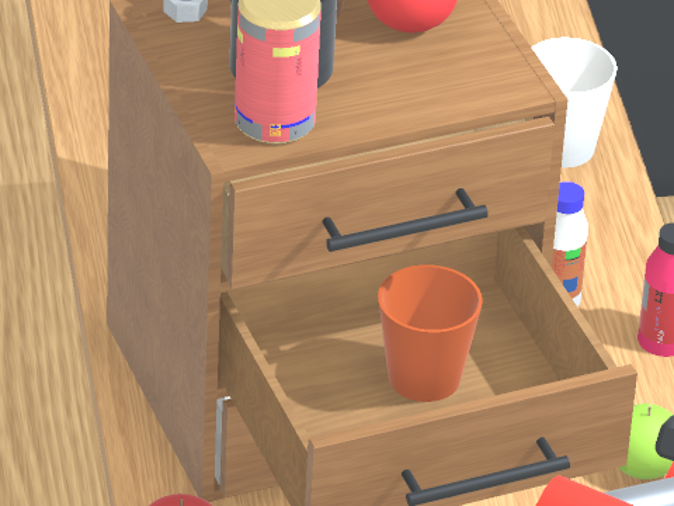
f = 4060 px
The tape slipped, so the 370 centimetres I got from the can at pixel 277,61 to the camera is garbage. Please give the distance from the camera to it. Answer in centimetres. 322
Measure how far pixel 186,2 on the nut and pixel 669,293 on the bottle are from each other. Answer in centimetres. 53
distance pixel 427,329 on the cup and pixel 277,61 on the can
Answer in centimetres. 32
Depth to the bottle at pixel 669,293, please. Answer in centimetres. 360
